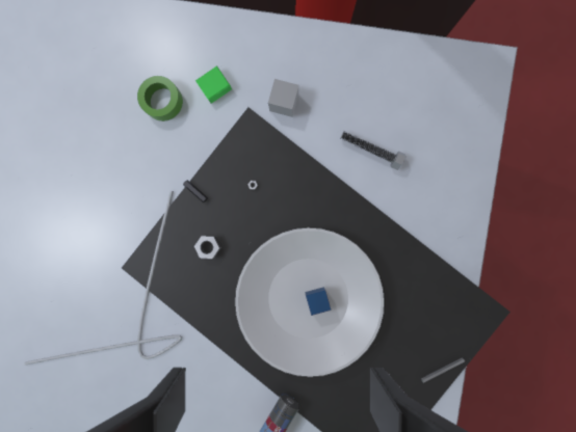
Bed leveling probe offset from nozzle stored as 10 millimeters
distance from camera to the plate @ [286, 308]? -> Around 421 millimeters.
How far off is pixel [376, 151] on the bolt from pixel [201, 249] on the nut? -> Roughly 239 millimeters in a straight line.
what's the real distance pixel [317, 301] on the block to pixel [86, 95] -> About 381 millimeters apart.
